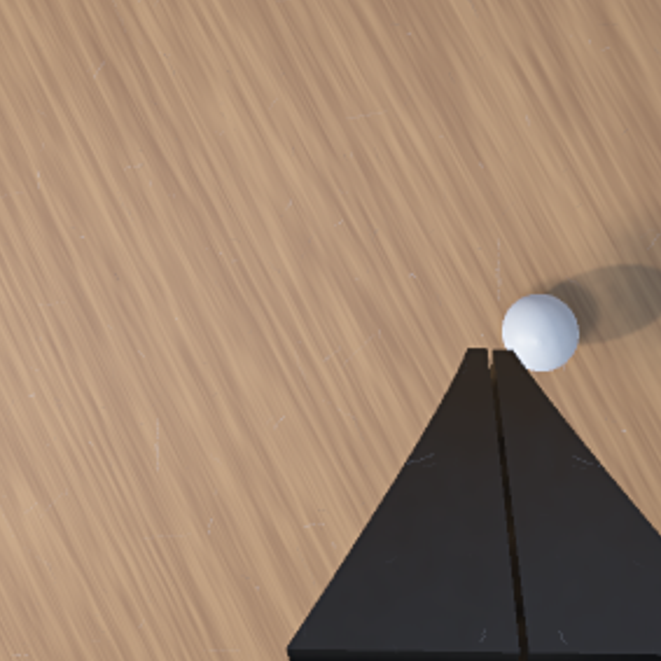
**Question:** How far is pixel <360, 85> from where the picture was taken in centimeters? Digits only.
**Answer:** 20

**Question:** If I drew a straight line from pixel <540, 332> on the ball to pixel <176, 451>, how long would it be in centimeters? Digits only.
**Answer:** 17

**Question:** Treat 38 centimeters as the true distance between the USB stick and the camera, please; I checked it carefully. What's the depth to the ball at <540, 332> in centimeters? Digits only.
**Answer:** 18

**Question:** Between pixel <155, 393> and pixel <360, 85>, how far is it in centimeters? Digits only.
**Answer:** 16

